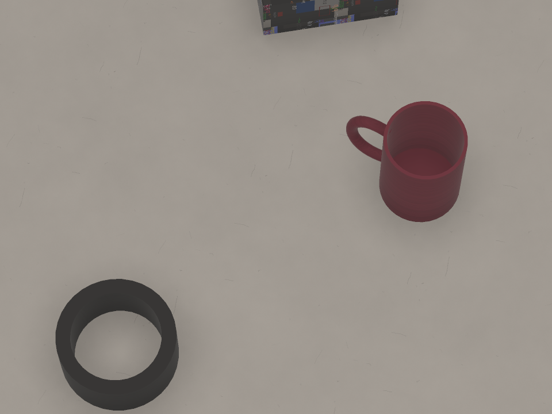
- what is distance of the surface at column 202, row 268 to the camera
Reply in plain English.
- About 2.15 meters from the camera.
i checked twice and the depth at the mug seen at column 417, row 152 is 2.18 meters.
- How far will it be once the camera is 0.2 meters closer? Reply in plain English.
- That would be 1.98 meters.
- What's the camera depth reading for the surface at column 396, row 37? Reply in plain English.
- That's 2.22 meters.
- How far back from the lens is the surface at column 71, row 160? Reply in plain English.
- The camera is 2.18 meters from the surface at column 71, row 160.
